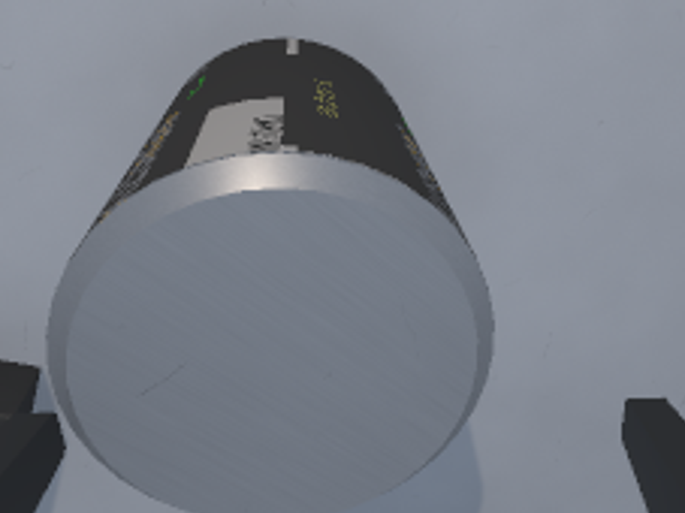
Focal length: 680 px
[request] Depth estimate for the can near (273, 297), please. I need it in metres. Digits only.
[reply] 0.109
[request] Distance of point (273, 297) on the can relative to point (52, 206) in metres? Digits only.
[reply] 0.134
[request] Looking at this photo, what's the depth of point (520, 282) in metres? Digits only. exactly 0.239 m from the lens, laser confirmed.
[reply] 0.239
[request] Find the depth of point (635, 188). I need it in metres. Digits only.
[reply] 0.225
